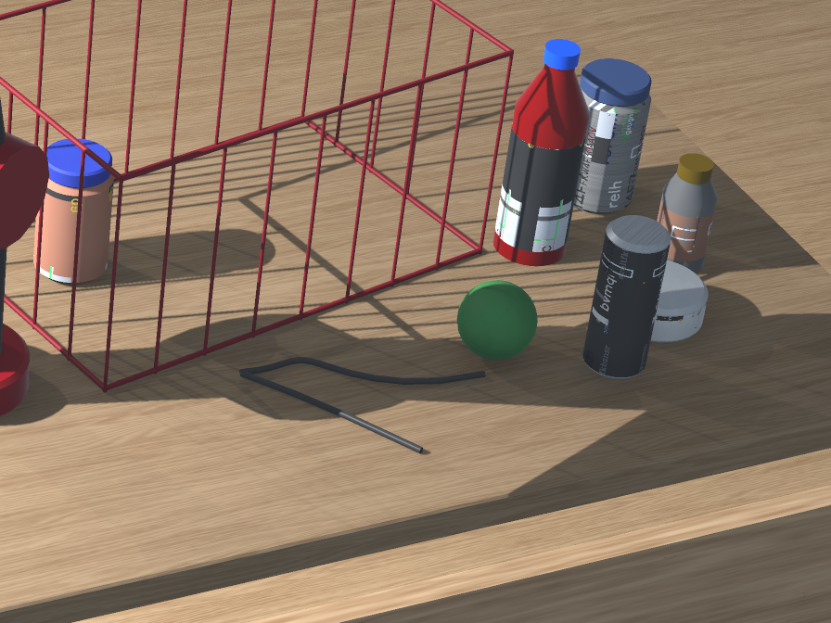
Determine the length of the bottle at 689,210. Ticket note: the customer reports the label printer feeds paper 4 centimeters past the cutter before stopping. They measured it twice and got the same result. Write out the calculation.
Depth ≈ 264.3 cm
Edges: (676, 261), (698, 154)
Apparent span = √((698 − 676)² + (261 − 154)²) = 109 px
Focal length ≈ 3040 px
True span = depth × apparent span ÷ focal length = 264.3 × 109 ÷ 3040 = 9.5 cm
